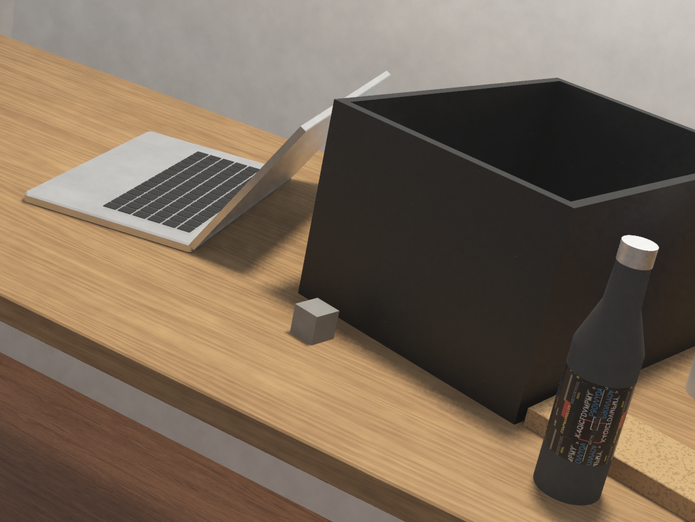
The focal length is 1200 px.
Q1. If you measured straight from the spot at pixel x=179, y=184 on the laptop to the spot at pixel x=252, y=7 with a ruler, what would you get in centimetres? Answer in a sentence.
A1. Between the spot at pixel x=179, y=184 on the laptop and the spot at pixel x=252, y=7, the distance is 77.5 cm.

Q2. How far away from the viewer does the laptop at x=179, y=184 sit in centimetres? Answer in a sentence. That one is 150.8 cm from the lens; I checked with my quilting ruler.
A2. The laptop at x=179, y=184 sits 150.8 cm from the camera.

